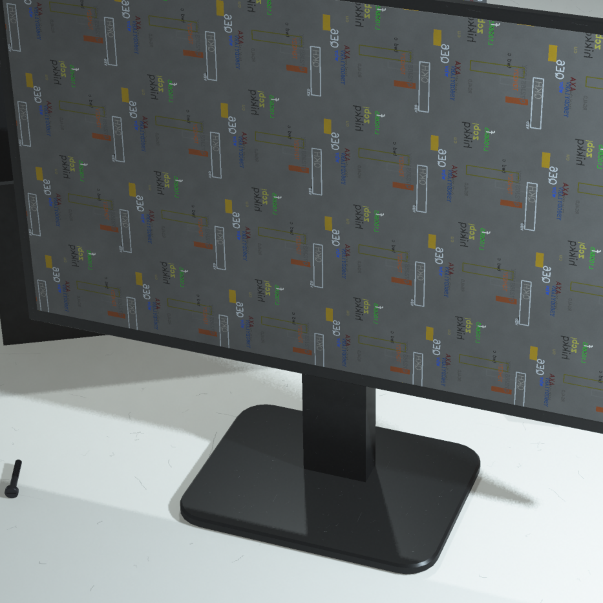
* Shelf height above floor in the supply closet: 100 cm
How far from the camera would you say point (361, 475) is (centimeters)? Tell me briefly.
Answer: The distance from the camera to point (361, 475) is 148 centimeters.
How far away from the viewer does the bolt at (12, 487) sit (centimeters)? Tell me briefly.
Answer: In camera coordinates, the bolt at (12, 487) has a depth of 149 centimeters.
